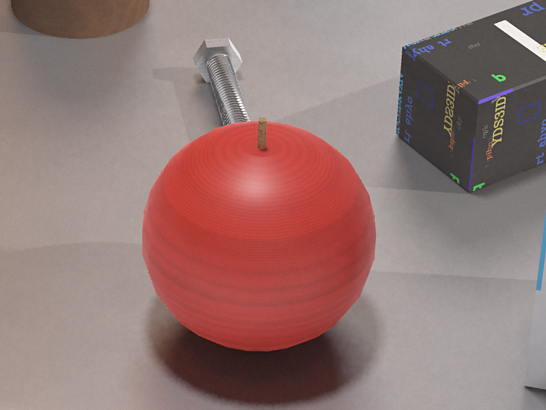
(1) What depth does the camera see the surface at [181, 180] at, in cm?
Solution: 68.9 cm.
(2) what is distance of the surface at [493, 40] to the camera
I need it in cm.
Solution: 80 cm.
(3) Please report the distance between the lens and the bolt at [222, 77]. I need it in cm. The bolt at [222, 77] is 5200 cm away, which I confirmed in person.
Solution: About 82.4 cm, going by the photo. Is 5200 cm a typo?
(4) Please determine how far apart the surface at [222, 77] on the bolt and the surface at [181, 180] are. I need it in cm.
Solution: 14.1 cm.
